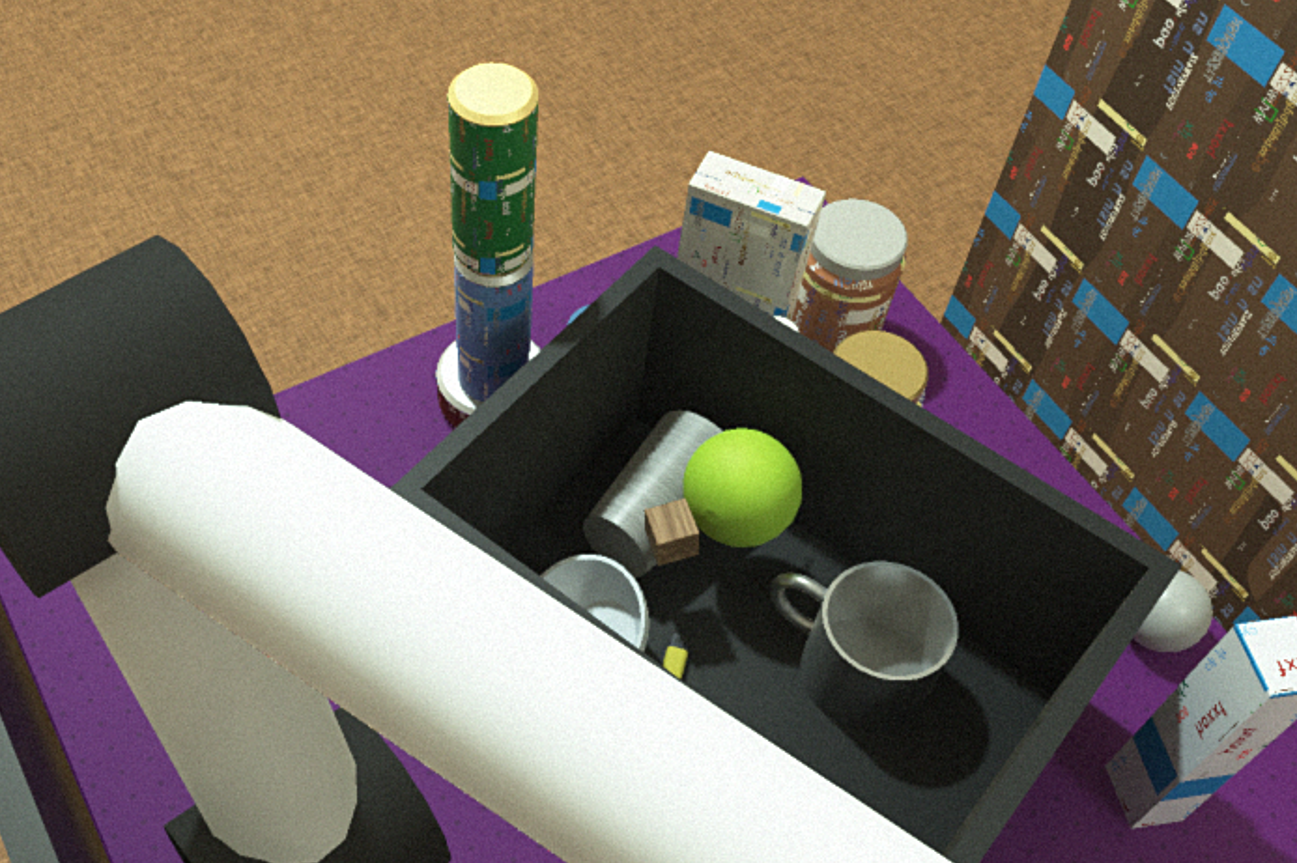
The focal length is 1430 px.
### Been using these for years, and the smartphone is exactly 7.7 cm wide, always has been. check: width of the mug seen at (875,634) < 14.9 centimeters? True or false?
true

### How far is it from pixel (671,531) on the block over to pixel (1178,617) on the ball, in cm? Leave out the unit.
34.1

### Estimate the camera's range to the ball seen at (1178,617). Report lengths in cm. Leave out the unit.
93.7

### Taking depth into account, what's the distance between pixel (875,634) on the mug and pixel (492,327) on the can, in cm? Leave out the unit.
33.5

